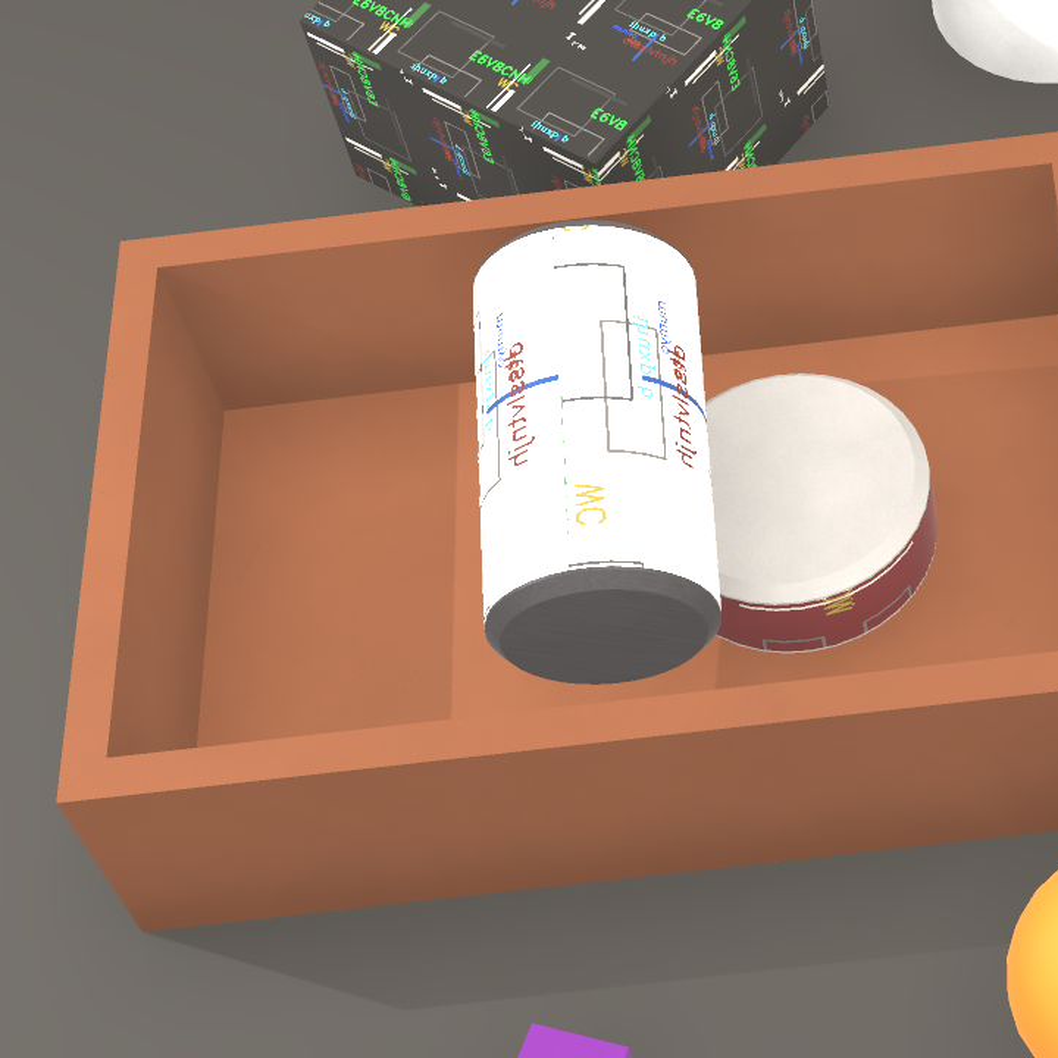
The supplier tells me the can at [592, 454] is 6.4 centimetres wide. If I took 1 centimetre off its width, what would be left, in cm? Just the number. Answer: 5.4
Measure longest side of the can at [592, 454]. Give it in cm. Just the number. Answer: 13.4
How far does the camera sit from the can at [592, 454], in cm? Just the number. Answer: 79.4
